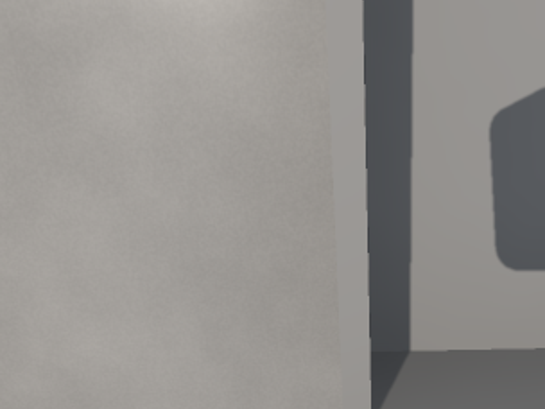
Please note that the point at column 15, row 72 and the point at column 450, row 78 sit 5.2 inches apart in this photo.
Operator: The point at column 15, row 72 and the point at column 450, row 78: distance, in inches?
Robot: 5.2 inches.
